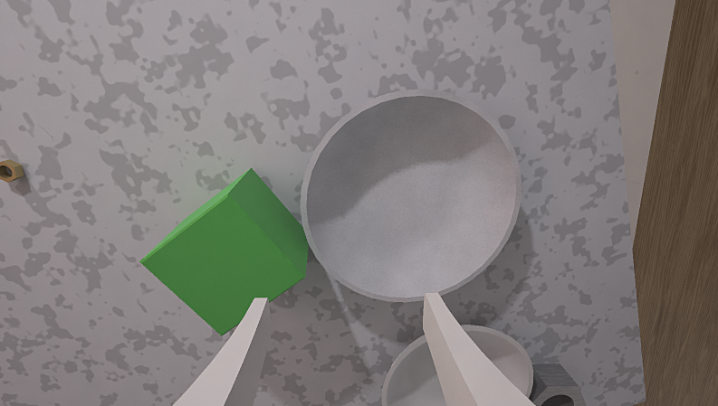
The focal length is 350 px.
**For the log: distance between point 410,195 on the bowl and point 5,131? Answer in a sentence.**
The 3D distance between point 410,195 on the bowl and point 5,131 comes to 211 mm.

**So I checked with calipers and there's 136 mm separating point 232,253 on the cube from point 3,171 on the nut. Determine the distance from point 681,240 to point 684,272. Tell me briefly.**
Point 681,240 and point 684,272 are 156 mm apart.

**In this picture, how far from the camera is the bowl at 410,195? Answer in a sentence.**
The distance between the lens and the bowl at 410,195 is 201 mm.

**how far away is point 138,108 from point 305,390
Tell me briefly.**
The 3D distance between point 305,390 and point 138,108 comes to 205 mm.

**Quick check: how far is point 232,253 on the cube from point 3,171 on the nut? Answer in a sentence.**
The straight-line distance between point 232,253 on the cube and point 3,171 on the nut is 136 mm.

